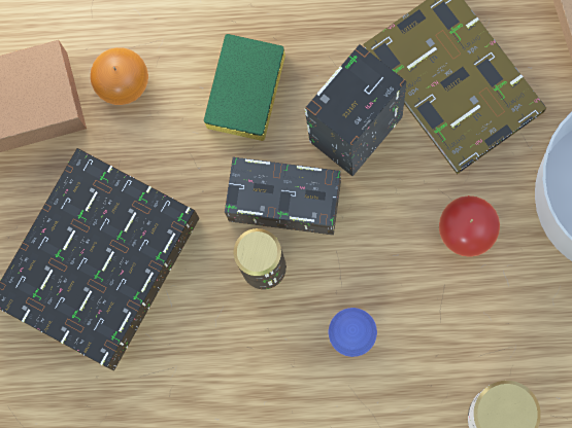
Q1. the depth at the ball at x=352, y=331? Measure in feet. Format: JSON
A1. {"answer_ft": 6.1}

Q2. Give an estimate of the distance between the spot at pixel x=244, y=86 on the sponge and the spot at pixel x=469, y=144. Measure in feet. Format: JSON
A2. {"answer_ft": 0.9}

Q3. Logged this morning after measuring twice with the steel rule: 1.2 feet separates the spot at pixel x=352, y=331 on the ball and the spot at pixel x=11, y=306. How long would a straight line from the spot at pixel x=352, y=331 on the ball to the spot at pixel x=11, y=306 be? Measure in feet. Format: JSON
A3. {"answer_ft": 1.2}

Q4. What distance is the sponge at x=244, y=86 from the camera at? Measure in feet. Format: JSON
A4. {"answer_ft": 6}

